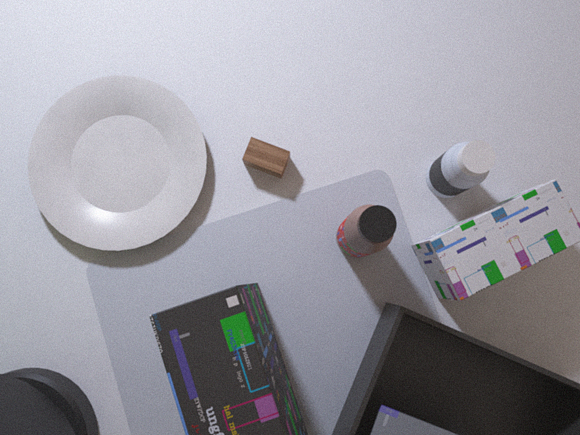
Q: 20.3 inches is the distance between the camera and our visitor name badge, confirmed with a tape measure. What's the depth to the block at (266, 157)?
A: about 21.4 inches
